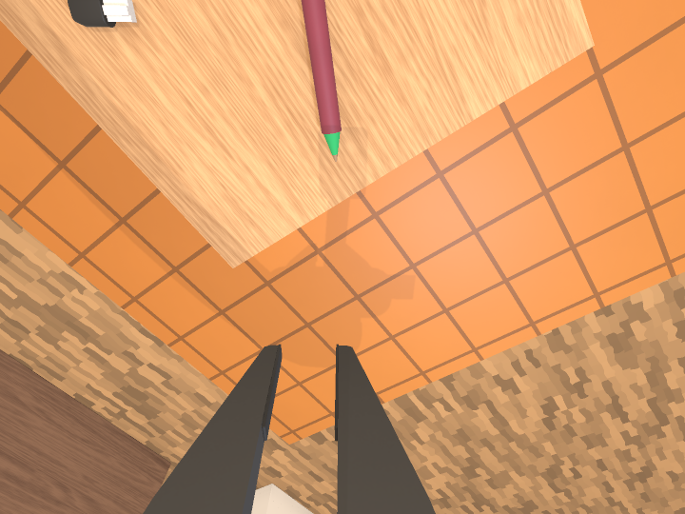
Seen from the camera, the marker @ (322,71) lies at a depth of 9.5 inches.
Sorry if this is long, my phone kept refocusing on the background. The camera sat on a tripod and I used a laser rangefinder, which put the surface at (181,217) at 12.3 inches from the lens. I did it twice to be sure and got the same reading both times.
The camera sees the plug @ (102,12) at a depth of 9.1 inches.
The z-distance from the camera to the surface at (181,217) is 12.3 inches.
